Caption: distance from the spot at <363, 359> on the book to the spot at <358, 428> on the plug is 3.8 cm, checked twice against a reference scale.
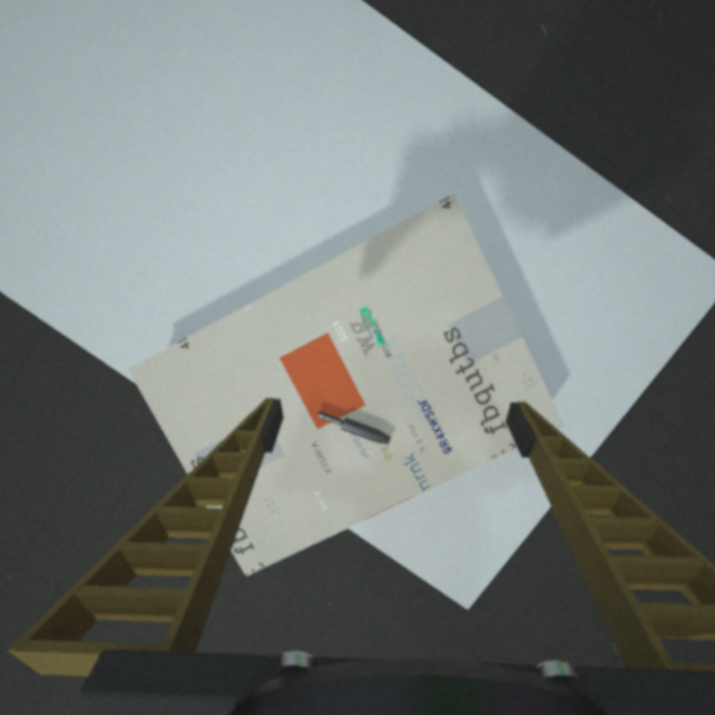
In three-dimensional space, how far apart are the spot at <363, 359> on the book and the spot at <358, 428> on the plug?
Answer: 3.8 cm
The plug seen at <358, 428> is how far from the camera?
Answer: about 18.9 cm
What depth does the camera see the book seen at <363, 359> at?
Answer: about 19.4 cm
